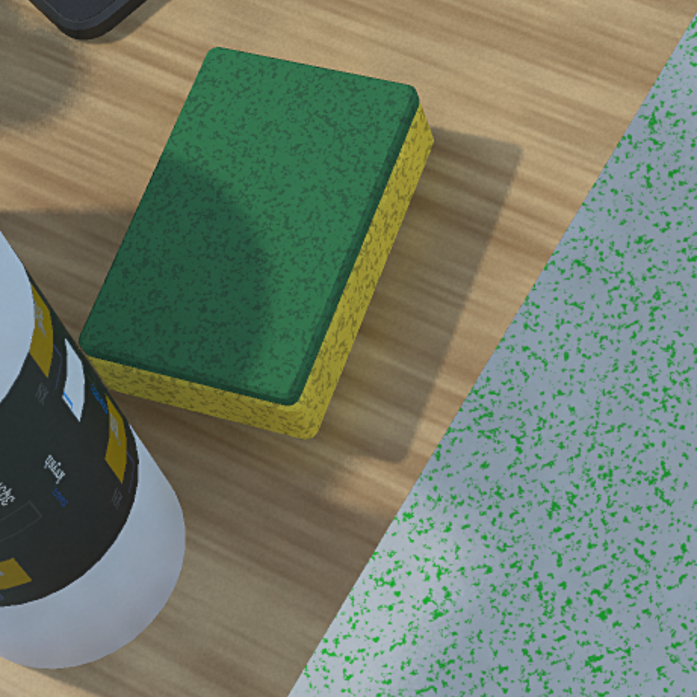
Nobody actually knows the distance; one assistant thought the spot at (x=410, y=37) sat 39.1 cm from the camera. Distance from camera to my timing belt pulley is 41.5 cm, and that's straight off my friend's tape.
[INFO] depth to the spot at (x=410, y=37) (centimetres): 67.7
